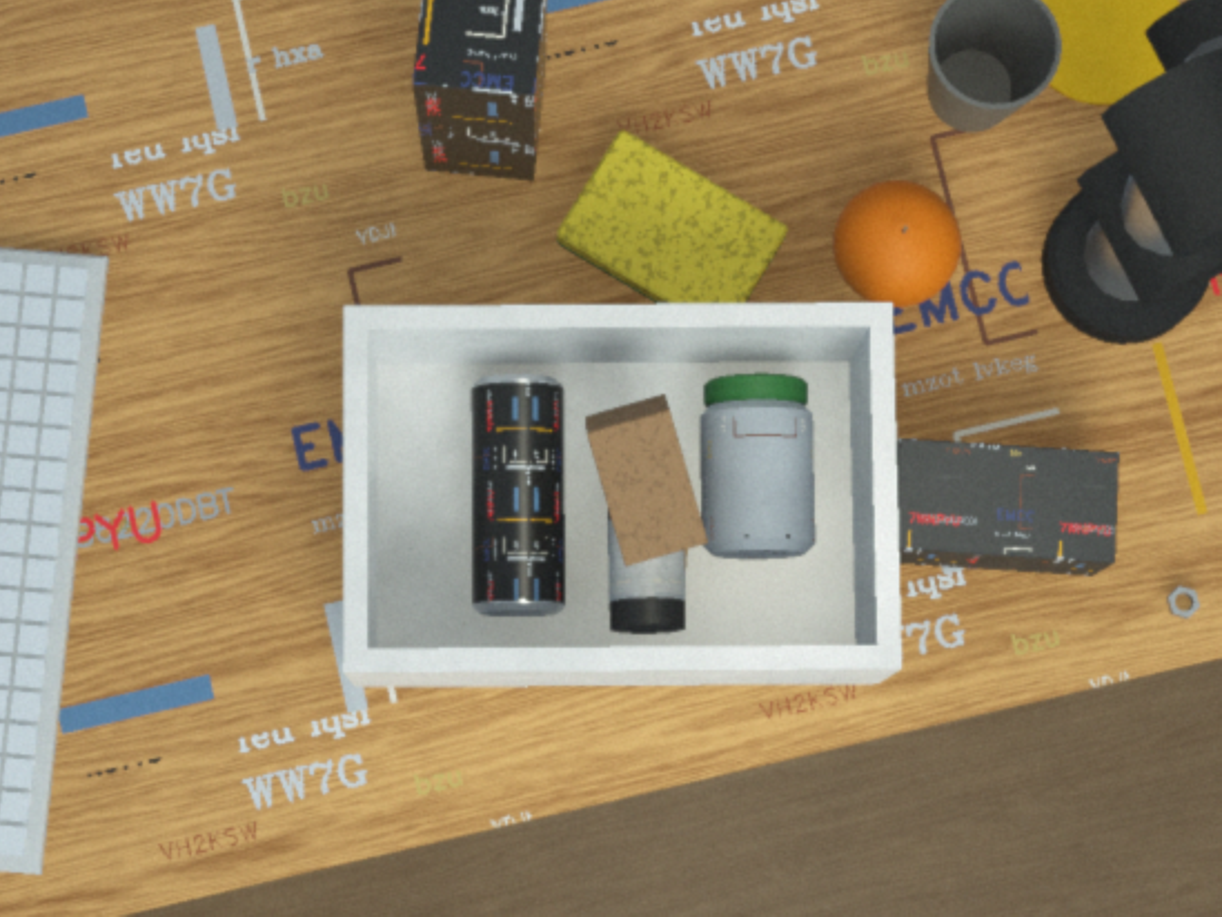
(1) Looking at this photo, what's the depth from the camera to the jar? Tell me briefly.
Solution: 1.79 m from the camera.
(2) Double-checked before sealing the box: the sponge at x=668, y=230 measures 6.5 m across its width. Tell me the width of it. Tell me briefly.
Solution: That 6.5 m doesn't fit this picture. I'd estimate 0.08 m.
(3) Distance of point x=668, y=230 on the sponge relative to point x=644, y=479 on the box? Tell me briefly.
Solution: 0.2 m
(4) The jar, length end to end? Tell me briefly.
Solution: It's about 0.1 m long.
